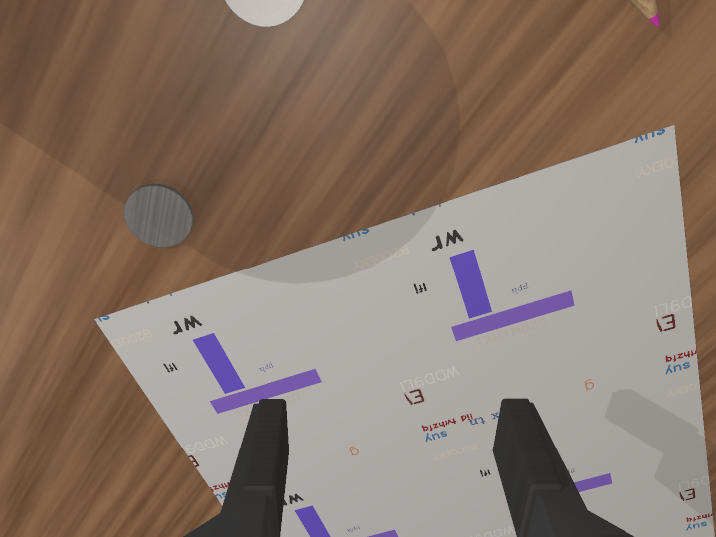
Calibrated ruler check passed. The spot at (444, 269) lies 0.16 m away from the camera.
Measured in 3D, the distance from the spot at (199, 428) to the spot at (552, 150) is 0.13 m.
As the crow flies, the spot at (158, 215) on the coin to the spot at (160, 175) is 0.01 m.
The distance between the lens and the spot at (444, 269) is 0.16 m.
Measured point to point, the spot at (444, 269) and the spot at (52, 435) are 0.13 m apart.
